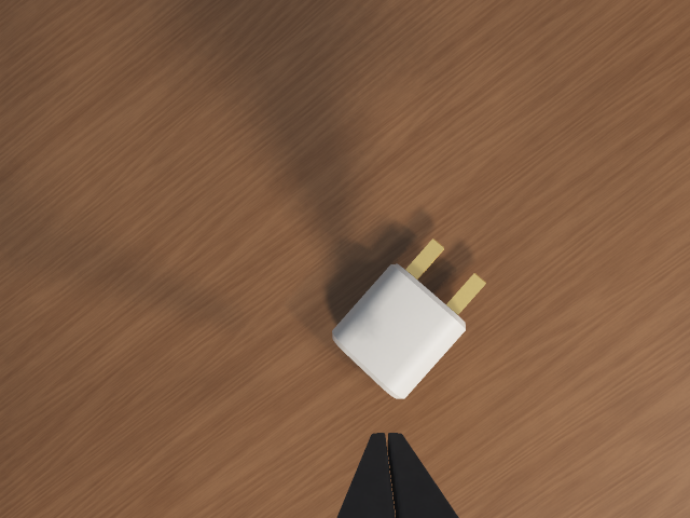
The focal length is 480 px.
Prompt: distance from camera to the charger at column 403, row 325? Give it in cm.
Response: 19.1 cm.

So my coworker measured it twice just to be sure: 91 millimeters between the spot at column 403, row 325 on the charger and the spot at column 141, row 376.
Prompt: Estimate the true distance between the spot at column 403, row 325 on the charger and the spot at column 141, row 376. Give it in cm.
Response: 9.1 cm.

